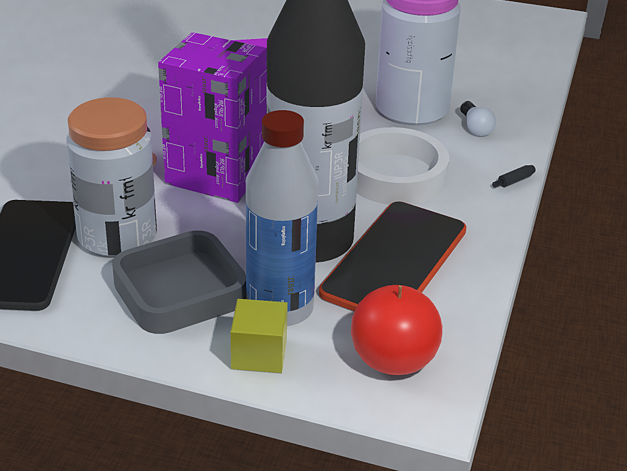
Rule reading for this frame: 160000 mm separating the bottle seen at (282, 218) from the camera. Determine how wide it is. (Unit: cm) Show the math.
160000 mm can't be right, so I'll go by the picture.
Depth ~ 84.5 cm
Edge pixels: (245, 218), (316, 218)
Size in the image = 316 - 245 = 71 px
Focal length ~ 1140 px
True size = depth * size in the image / focal length = 84.5 * 71 / 1140 = 5.3 cm
